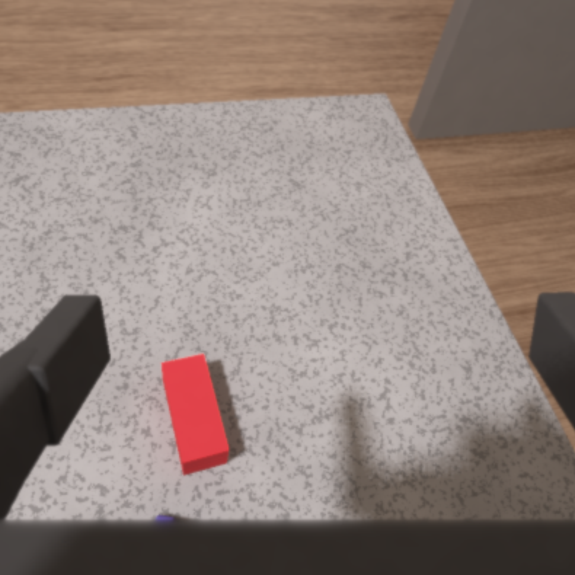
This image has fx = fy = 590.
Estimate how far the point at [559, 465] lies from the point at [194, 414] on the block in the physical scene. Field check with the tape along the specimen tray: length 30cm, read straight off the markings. 23.9cm.
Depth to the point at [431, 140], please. 150.7cm.
